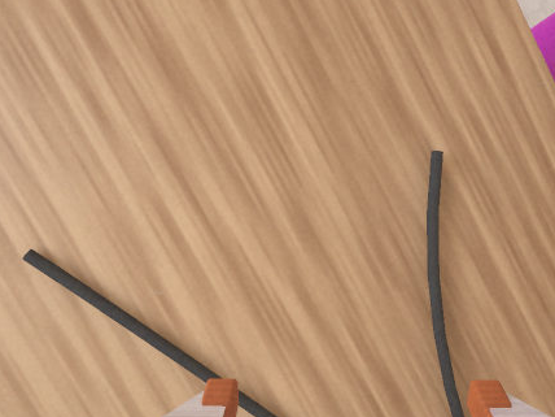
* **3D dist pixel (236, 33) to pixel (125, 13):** 4.9 cm.
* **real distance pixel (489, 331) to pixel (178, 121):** 18.3 cm.
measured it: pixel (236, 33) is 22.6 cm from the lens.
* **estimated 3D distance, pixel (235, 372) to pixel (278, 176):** 9.4 cm.
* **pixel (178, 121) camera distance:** 22.3 cm.
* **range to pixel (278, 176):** 22.6 cm.
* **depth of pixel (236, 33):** 22.6 cm.
